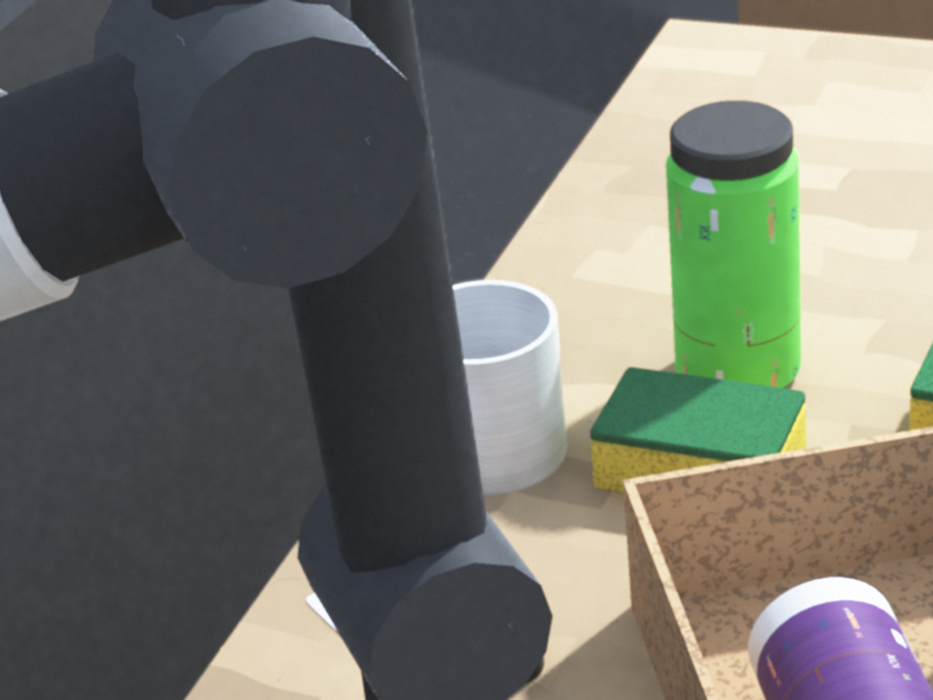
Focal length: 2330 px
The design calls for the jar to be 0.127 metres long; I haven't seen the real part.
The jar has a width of 0.067 metres.
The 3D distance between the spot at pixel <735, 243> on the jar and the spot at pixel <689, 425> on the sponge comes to 0.096 metres.
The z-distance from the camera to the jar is 1.185 metres.
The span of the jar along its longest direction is 0.147 metres.
